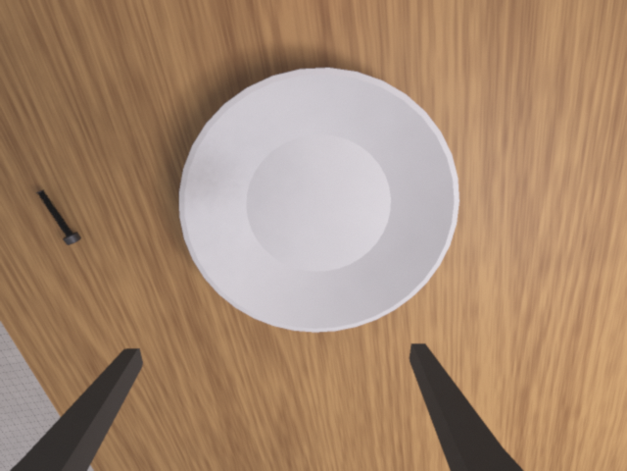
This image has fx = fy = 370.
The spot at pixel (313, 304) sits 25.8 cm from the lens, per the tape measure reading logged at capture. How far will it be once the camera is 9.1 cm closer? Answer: 16.7 cm.
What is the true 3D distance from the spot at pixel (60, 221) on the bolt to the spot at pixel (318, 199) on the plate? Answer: 16.6 cm.
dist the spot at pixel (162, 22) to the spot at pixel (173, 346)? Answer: 22.1 cm.
